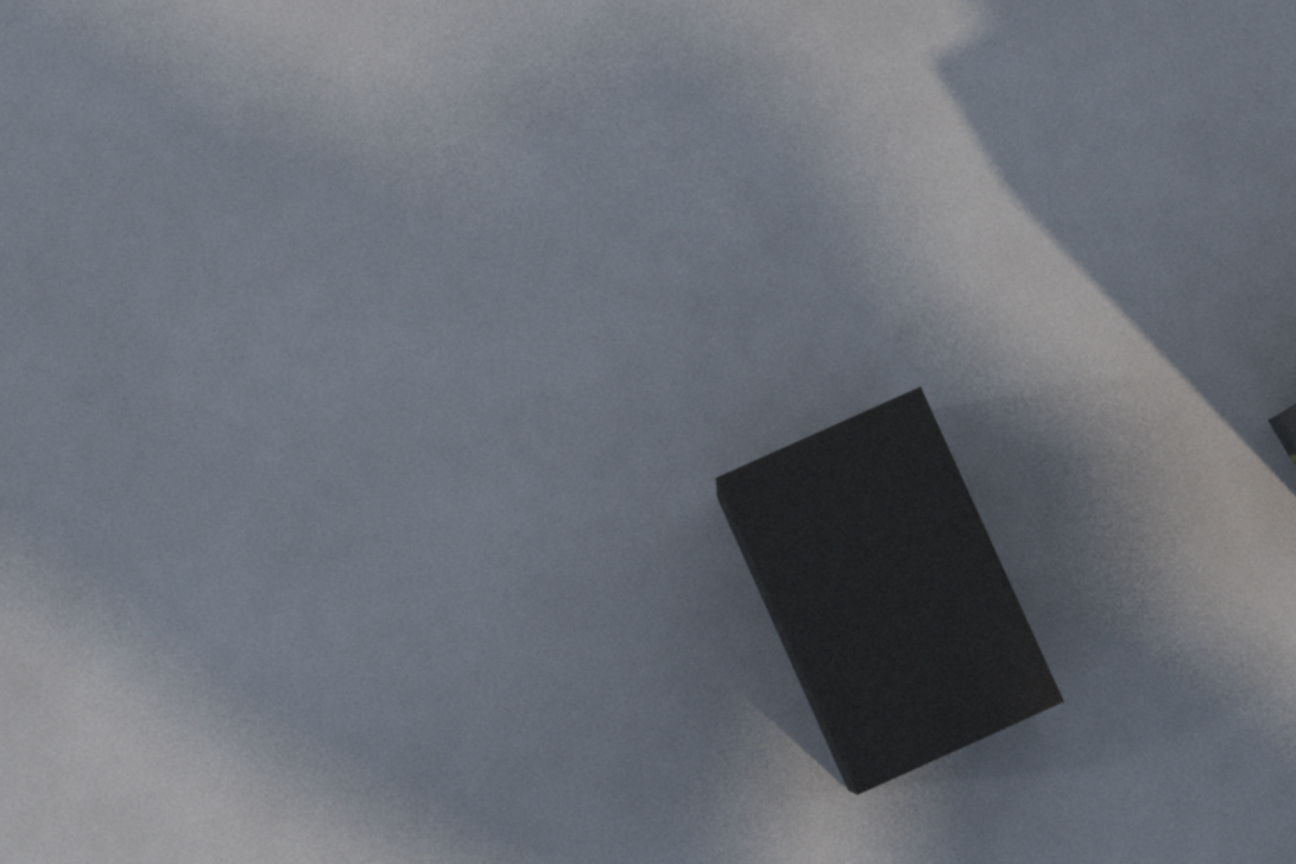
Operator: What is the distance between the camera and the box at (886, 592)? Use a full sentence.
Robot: The z-distance from the camera to the box at (886, 592) is 61 cm.
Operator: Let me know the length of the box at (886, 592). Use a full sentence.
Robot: Along its longest axis, the box at (886, 592) measures 6.2 cm.
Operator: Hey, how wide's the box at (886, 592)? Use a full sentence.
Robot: The true width of the box at (886, 592) is 4.2 cm.
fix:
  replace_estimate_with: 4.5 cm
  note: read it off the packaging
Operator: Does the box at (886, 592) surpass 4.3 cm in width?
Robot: Yes.
